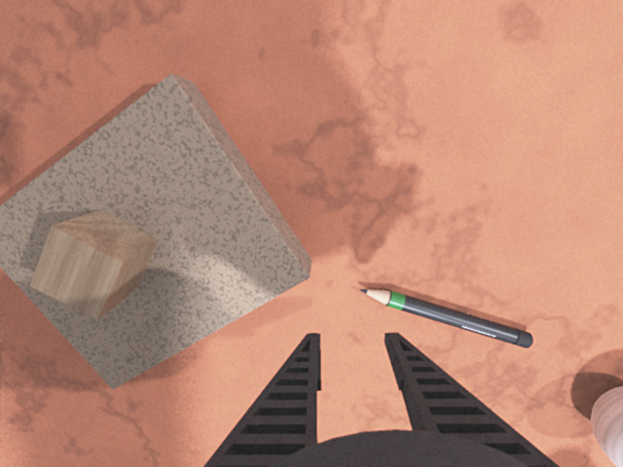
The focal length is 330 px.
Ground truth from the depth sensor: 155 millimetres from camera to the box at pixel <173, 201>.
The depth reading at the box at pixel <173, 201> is 155 millimetres.
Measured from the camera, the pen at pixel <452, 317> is 183 millimetres away.
